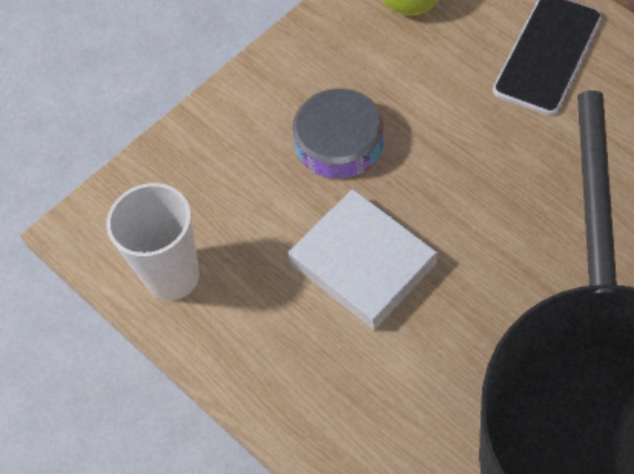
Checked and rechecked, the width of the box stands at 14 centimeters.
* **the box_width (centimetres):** 14
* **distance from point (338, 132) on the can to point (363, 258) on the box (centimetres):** 17
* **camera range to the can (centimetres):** 143
